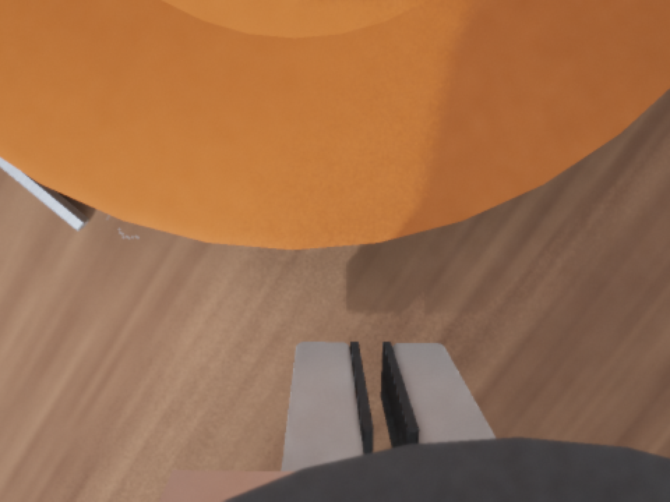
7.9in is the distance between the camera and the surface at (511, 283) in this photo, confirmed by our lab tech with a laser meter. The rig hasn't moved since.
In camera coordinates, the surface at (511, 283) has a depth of 7.9in.
